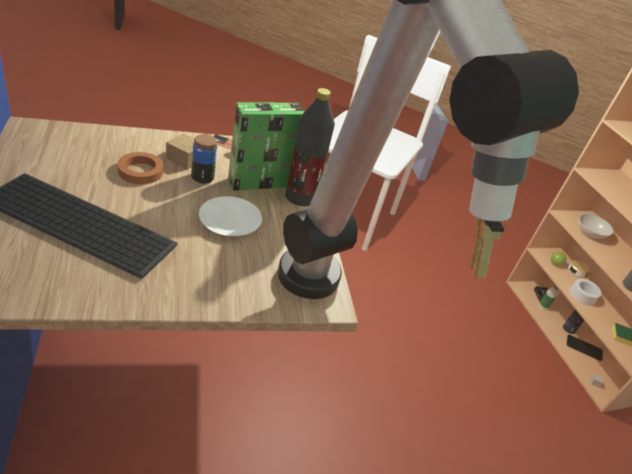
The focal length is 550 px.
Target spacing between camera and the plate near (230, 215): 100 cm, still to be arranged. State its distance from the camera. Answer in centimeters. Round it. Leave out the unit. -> 137
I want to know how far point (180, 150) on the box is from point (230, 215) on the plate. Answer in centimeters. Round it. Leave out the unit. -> 25
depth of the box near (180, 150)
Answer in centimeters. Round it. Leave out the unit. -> 146
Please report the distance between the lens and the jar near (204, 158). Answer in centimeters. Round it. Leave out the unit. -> 140
